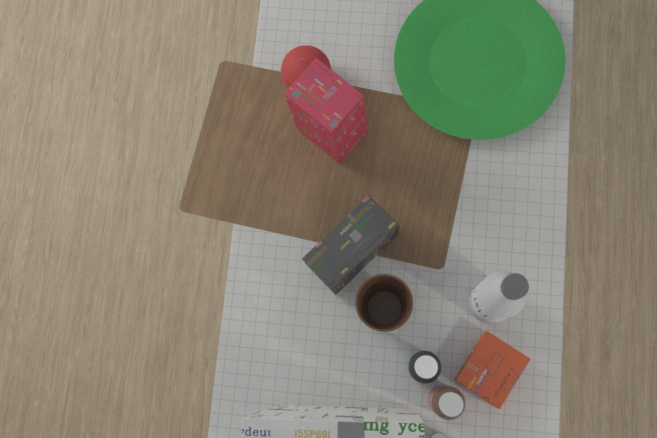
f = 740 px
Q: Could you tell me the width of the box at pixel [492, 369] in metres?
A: 0.073 m.
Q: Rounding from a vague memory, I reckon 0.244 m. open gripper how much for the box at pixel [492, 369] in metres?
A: 0.073 m.
